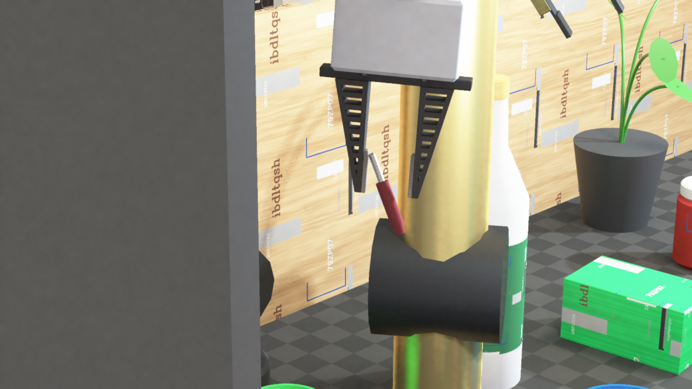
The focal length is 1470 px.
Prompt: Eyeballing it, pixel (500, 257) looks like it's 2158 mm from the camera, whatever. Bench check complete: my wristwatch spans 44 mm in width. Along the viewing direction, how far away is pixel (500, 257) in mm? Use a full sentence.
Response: The depth of pixel (500, 257) is 1183 mm.

